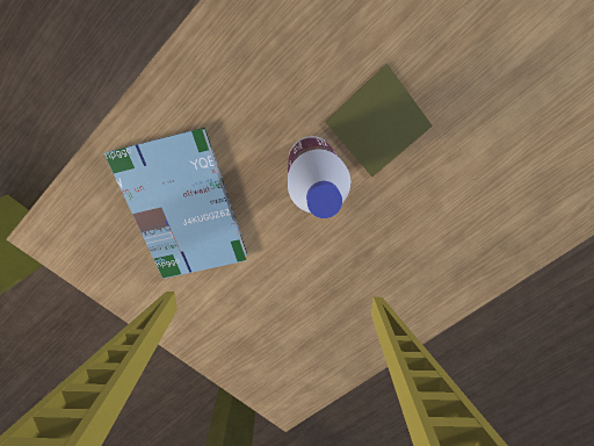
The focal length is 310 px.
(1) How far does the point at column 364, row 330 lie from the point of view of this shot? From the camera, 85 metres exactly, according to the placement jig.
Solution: 85 metres can't be right. It looks like about 0.547 metres.
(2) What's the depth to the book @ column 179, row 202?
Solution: 0.431 metres, roughly.
